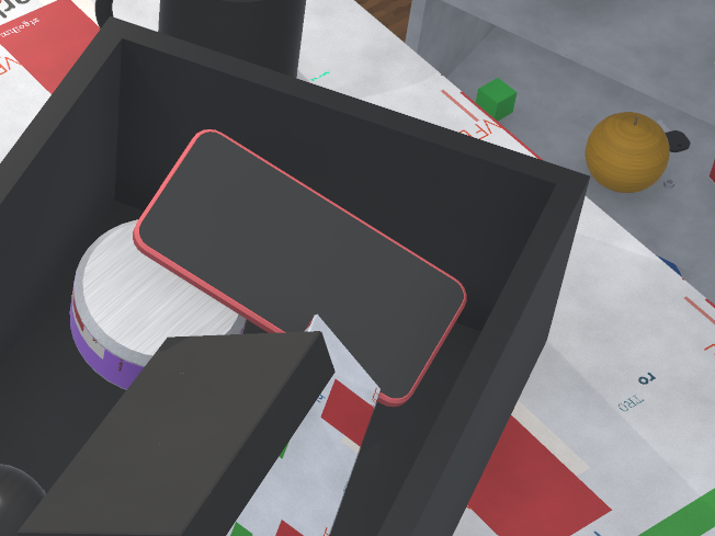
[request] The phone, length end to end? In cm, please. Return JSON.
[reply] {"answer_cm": 15.2}
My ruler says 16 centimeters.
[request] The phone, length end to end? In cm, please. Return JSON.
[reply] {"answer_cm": 16}
